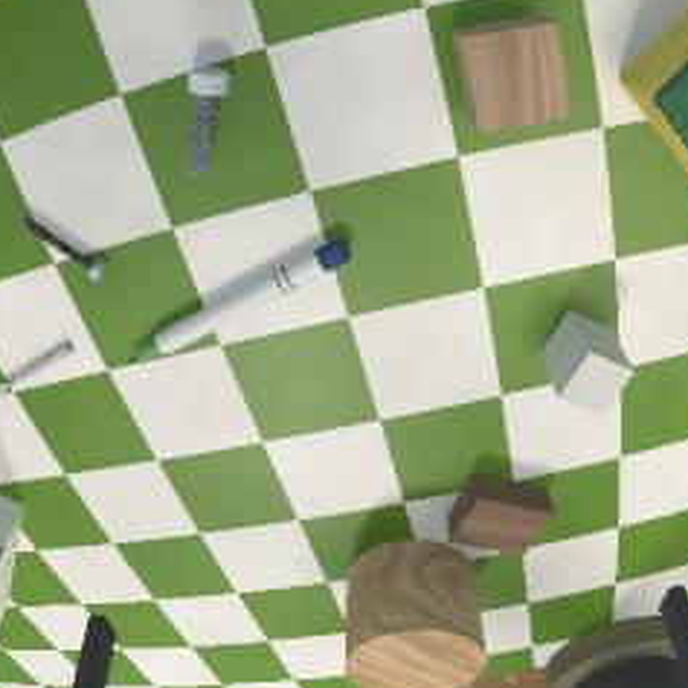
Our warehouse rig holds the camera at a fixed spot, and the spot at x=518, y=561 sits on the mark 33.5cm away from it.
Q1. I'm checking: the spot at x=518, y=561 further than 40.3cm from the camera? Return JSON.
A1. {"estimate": false}

